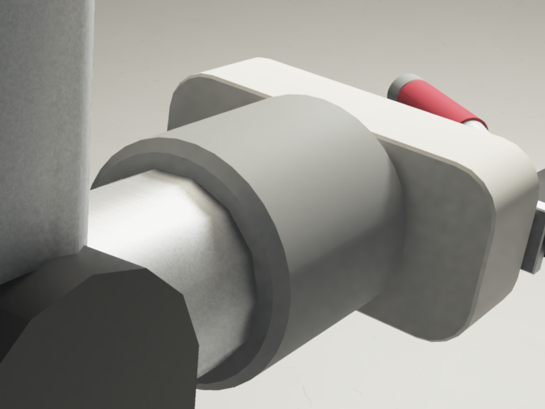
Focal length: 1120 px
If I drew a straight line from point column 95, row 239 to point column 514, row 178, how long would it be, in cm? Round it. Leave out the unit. 13
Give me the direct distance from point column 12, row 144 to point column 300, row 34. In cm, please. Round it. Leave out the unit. 127
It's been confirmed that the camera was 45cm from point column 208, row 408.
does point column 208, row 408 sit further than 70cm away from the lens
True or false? False.
